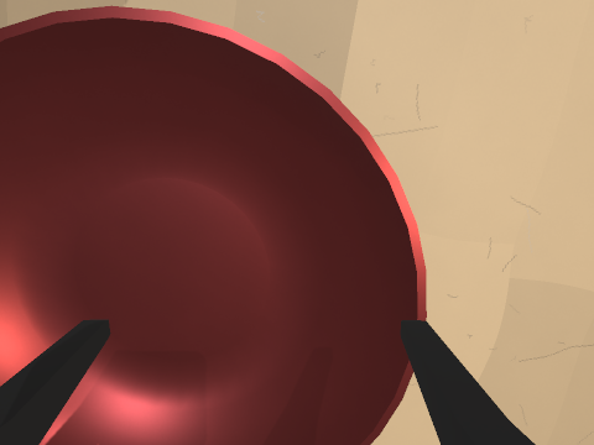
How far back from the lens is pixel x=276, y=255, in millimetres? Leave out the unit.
180
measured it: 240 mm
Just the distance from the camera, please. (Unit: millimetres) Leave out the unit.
240
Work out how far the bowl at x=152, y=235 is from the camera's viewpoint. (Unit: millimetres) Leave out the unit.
238
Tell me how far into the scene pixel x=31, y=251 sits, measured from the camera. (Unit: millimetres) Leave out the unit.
239
